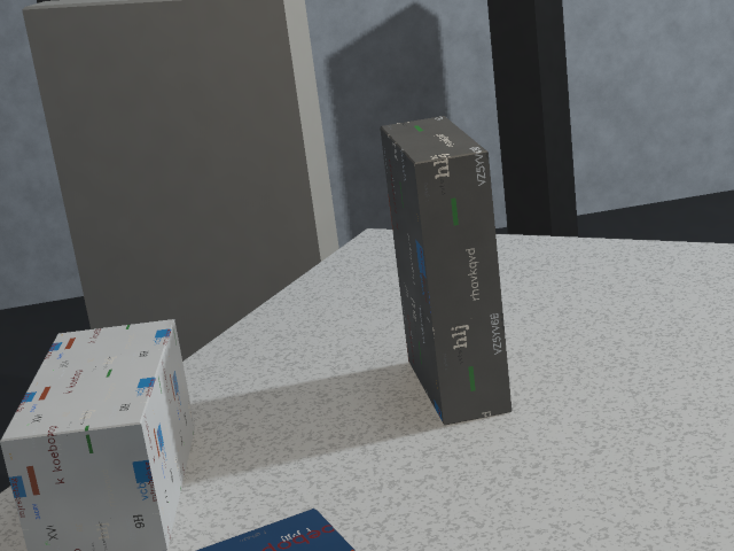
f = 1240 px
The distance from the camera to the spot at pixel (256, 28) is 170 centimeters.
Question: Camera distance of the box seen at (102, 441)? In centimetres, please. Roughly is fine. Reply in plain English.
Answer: 60 centimeters.

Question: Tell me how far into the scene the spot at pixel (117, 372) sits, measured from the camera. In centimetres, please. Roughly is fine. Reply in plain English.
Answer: 66 centimeters.

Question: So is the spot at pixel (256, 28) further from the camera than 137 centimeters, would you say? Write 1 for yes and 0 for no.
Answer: 1

